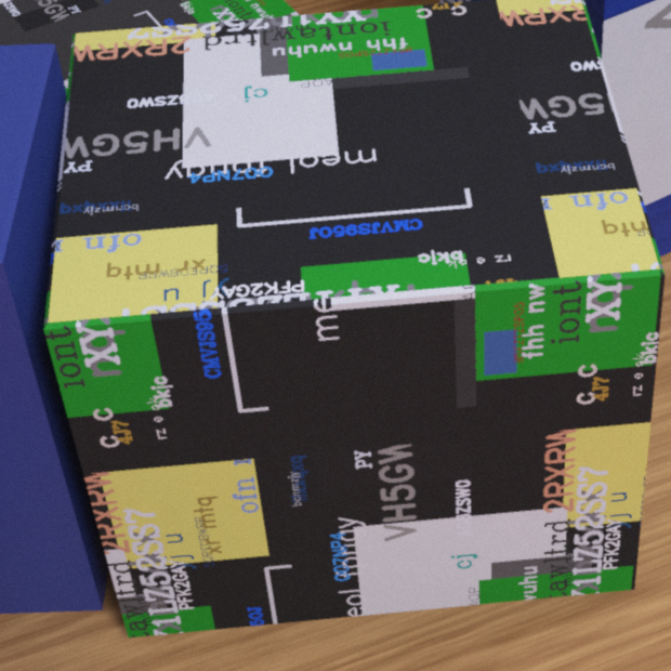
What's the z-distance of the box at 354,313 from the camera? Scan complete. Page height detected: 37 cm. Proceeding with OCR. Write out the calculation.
Physical size ≈ 10.3 cm
Edges: (46, 340), (662, 289)
Size in the image = sqrt((662 - 46)^2 + (340 - 289)^2) = 618 px
Focal length ≈ 1650 px
Depth = focal length * physical size / size in the image = 1650 * 10.3 / 618 = 27.5 cm
